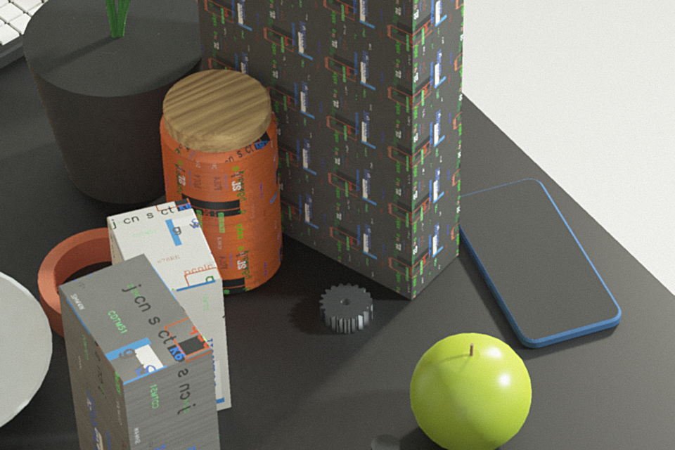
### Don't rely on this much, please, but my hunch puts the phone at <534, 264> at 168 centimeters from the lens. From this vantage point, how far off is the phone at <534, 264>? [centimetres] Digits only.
174

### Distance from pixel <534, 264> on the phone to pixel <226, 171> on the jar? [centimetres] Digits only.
24

